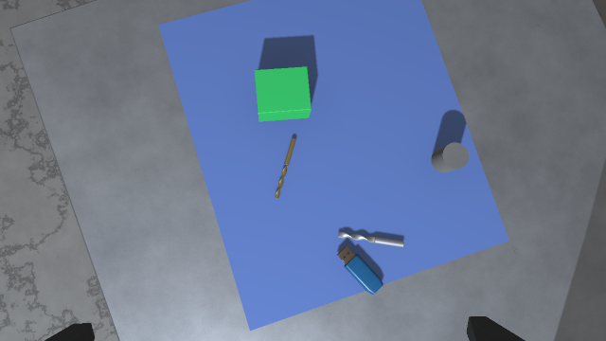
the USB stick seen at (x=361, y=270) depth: 39.6cm
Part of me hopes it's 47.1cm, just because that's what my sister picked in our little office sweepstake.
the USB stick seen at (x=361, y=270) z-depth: 39.6cm
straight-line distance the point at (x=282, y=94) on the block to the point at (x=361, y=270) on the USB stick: 17.5cm
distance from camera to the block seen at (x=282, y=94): 38.8cm
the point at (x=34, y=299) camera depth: 99.8cm
